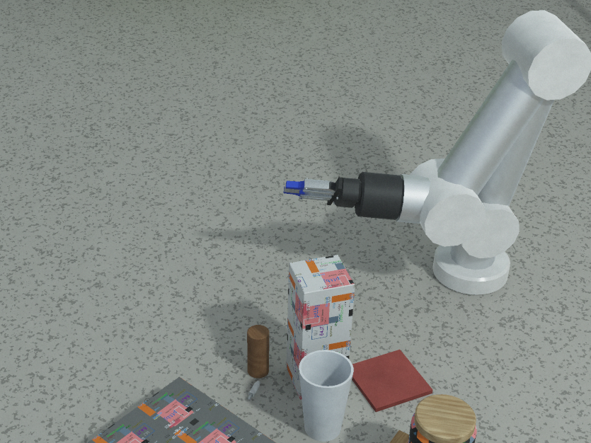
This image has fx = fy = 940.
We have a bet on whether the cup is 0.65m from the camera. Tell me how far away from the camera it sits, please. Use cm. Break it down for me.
Real span: about 12.3 cm
Opposite edges: (325, 350), (325, 441)
Span in pixels = 441 - 350 = 91 px
Depth = focal length * real span / span in pixels = 940 * 12.3 / 91 = 127.1 cm
